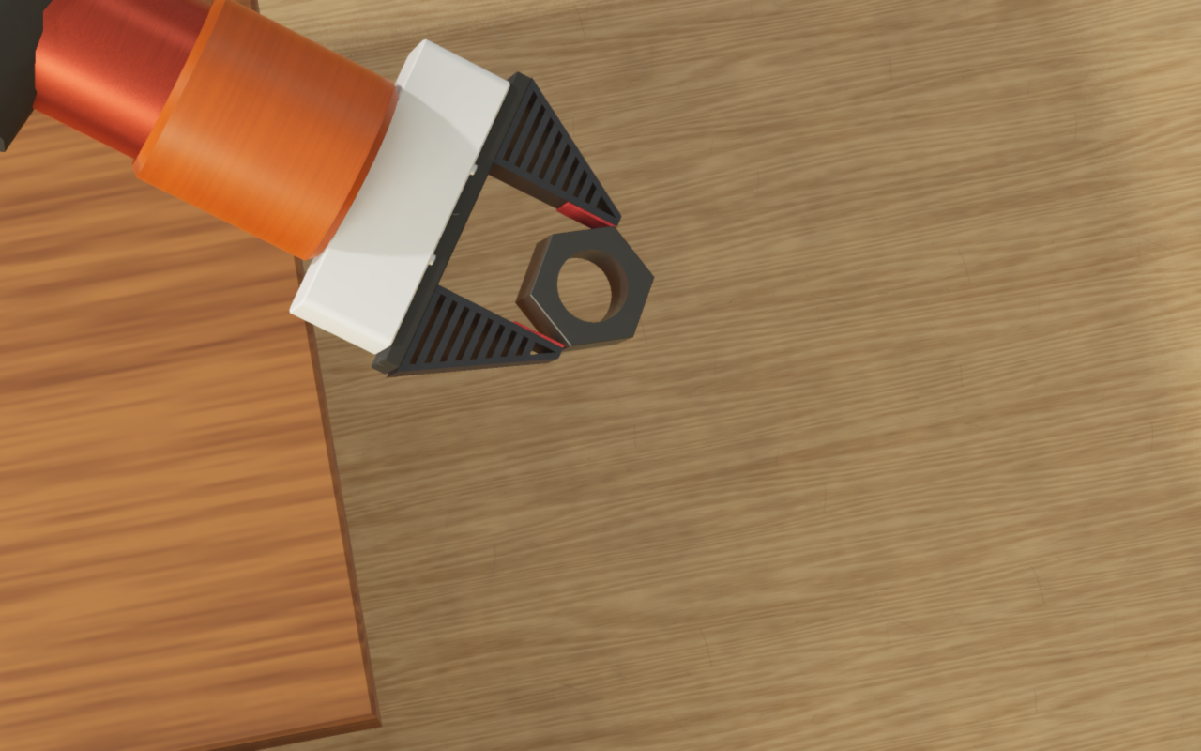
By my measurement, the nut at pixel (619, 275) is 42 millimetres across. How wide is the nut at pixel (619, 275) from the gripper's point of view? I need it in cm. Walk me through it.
Real size ~ 4.2 cm, as given
Answer: 4.2 cm
